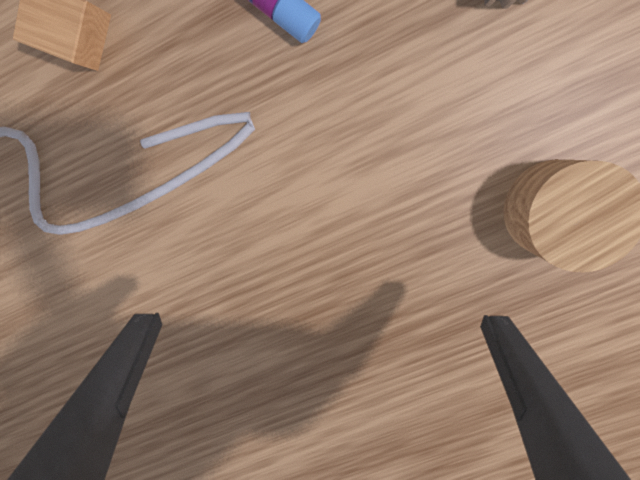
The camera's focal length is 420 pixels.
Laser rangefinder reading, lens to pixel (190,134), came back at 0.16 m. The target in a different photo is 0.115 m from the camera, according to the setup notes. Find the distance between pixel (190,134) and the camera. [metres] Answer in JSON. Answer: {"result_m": 0.16}
